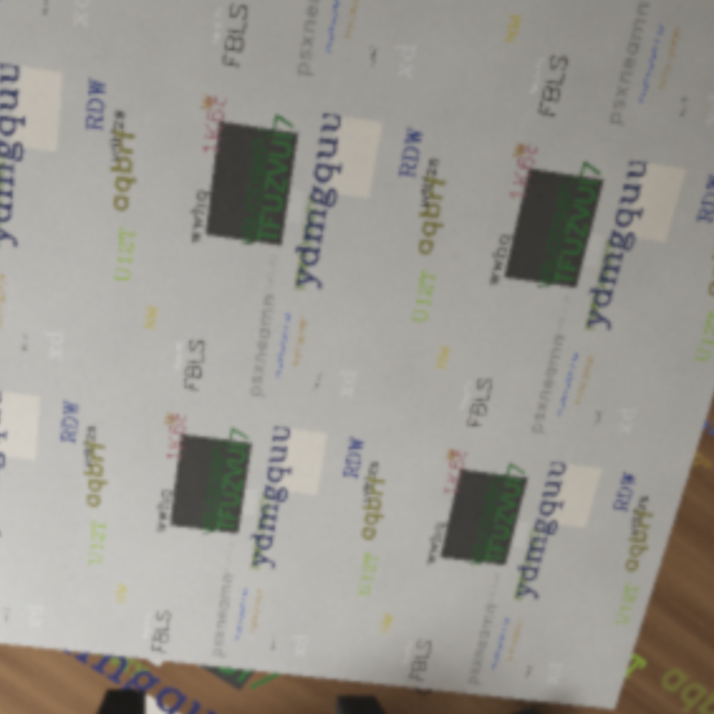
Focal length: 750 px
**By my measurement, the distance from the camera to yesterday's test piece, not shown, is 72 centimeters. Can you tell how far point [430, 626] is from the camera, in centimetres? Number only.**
24.2

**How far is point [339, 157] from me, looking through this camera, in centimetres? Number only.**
22.2

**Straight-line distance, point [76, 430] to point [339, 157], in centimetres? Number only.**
10.7

